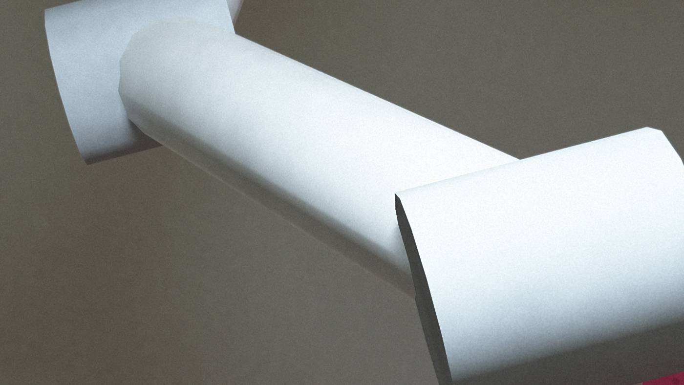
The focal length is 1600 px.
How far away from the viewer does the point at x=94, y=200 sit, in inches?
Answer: 74.2
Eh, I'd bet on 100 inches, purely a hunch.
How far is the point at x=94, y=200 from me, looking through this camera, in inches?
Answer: 74.2
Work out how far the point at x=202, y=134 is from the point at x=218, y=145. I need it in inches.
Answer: 0.7
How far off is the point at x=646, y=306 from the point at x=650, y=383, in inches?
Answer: 18.6
